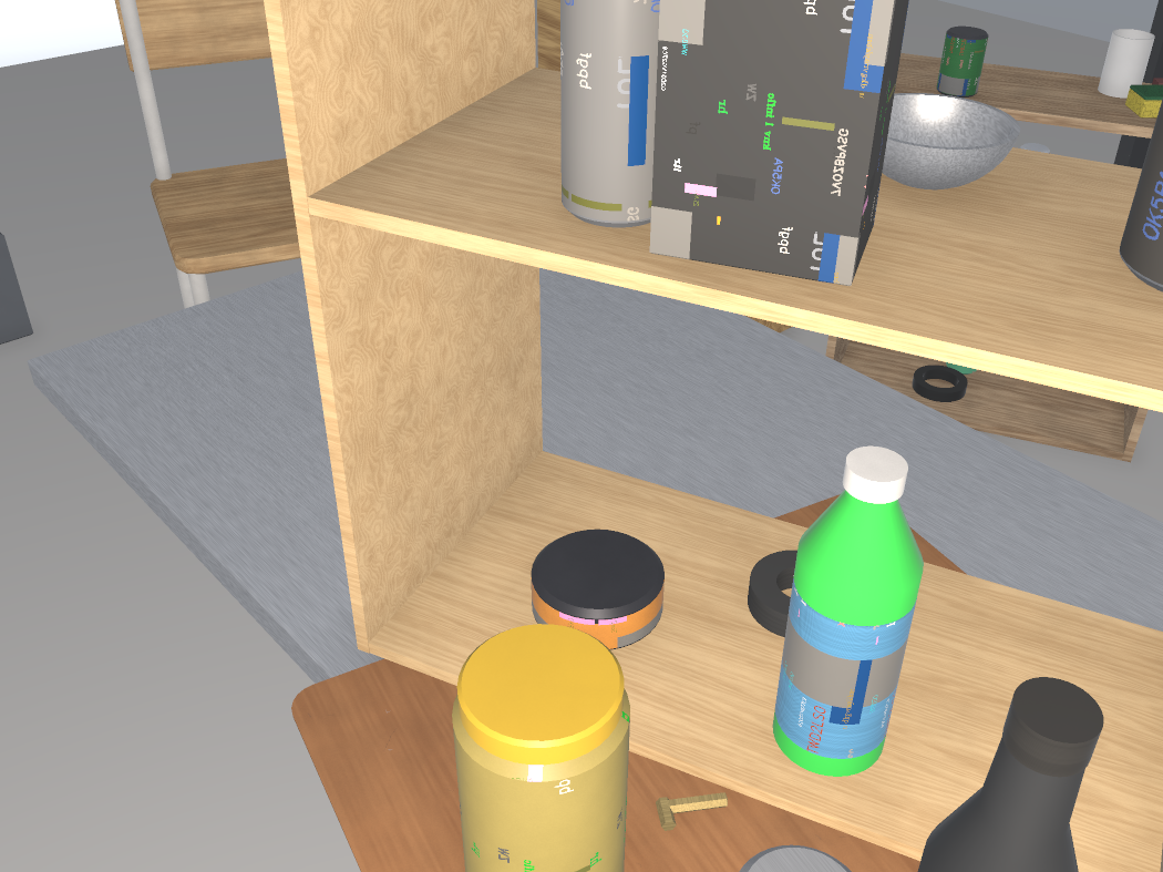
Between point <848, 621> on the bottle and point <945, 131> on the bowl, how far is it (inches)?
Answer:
10.3
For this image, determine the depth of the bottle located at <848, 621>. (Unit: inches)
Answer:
23
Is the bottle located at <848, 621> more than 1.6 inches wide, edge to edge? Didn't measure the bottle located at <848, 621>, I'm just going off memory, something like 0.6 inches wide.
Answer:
yes
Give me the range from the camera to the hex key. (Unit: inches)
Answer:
25
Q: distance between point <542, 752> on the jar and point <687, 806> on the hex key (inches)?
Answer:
6.6
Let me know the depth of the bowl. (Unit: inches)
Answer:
24.2
